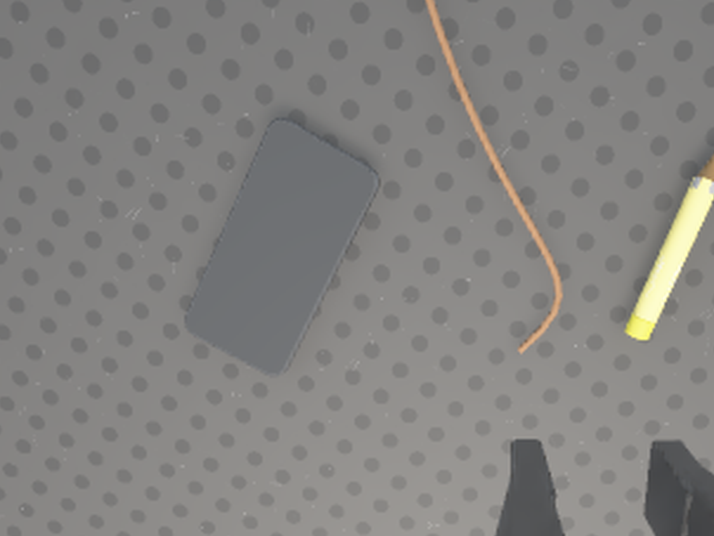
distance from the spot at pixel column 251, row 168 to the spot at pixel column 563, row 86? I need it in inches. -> 8
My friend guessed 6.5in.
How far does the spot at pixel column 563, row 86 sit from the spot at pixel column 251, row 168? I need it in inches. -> 8
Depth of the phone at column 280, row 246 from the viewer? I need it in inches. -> 16.6
